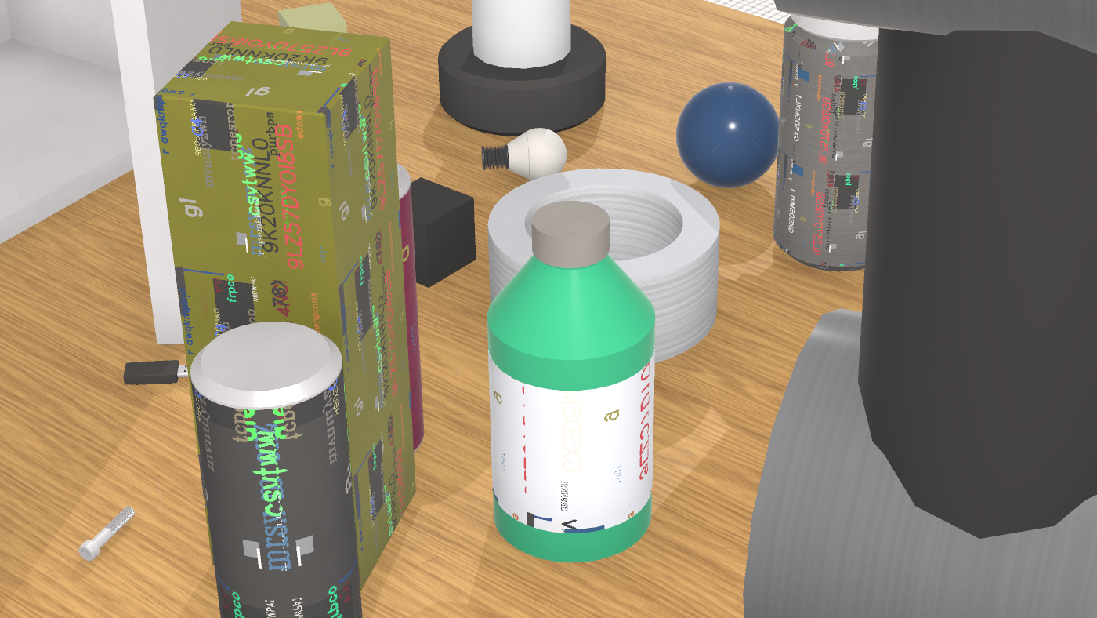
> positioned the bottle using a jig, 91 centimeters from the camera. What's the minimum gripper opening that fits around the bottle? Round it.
8 centimeters.
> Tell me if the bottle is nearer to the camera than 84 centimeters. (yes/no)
No.
